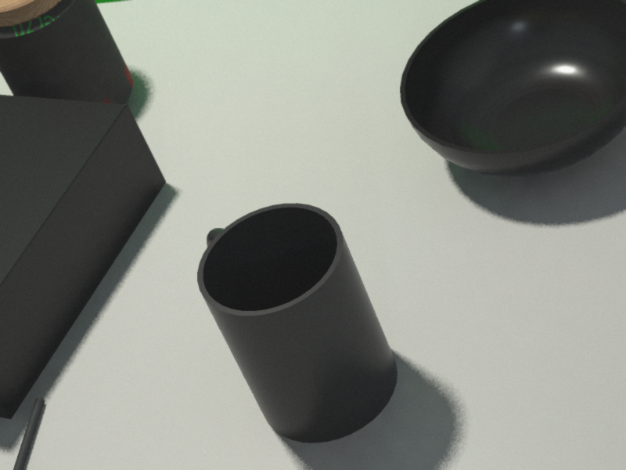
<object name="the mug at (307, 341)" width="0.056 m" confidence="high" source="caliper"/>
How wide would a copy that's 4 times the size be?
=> 0.224 m
